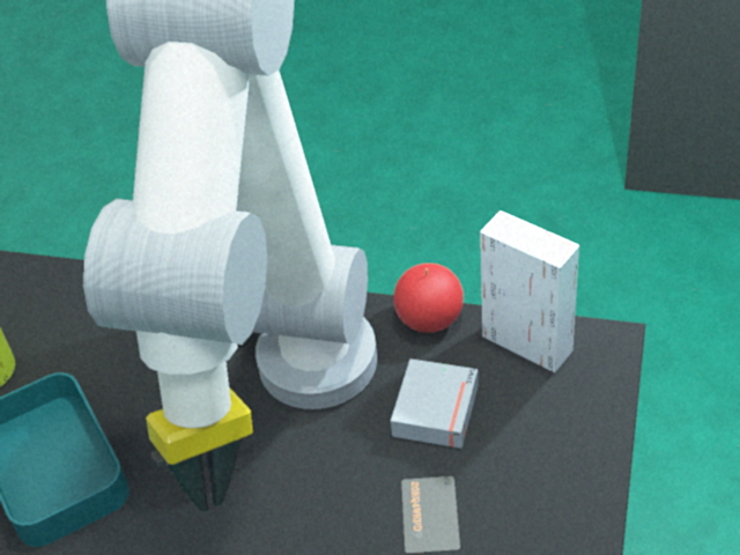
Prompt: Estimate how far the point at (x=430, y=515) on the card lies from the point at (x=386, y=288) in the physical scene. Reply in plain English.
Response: The distance is about 1149 millimetres.

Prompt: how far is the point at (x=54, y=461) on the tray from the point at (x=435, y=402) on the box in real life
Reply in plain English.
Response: Around 413 millimetres.

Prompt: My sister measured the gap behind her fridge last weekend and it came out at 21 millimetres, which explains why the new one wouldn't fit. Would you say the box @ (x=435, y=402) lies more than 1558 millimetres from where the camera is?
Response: No

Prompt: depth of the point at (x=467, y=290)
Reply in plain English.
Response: Approximately 2311 millimetres.

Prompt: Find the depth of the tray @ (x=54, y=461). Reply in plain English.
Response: Maybe 1288 millimetres.

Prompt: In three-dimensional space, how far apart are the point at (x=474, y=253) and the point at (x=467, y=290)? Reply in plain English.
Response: It comes to 101 millimetres.

